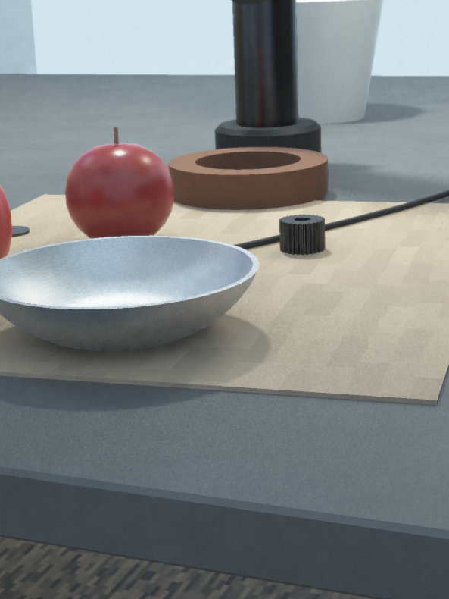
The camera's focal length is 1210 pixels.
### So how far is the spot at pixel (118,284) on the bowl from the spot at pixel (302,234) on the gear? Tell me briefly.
Just about 5.2 inches.

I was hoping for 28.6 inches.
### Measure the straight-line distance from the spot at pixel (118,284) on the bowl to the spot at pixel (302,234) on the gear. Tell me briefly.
Straight line: 5.2 inches.

